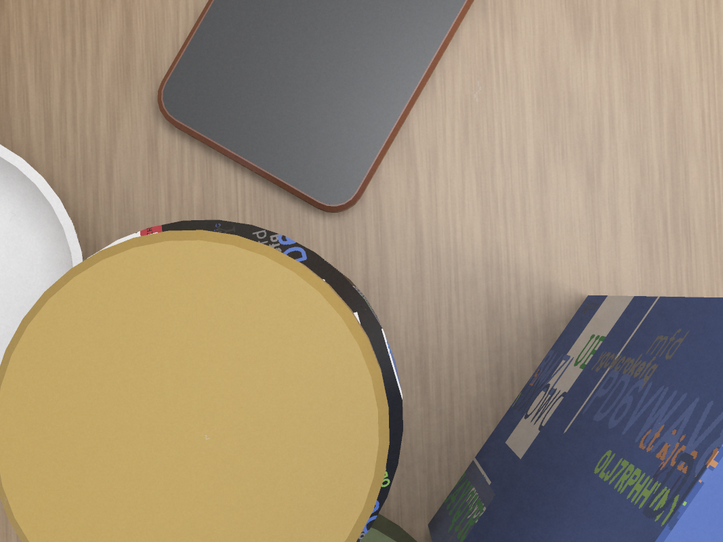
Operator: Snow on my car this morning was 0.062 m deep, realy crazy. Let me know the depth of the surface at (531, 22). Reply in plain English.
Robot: Roughly 0.32 m from the viewpoint.
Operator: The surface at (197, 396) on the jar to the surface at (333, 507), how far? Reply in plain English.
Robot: Approximately 0.032 m.
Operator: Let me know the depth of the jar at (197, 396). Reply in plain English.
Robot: Depth: 0.182 m.
